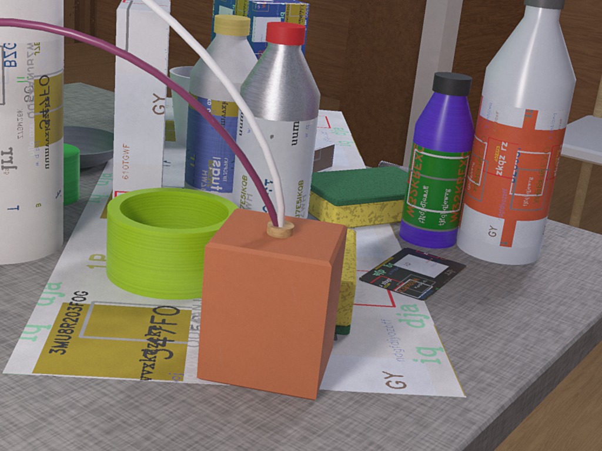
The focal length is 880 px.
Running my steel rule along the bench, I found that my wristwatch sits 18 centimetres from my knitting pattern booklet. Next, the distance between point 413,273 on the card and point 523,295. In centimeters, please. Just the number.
8.3
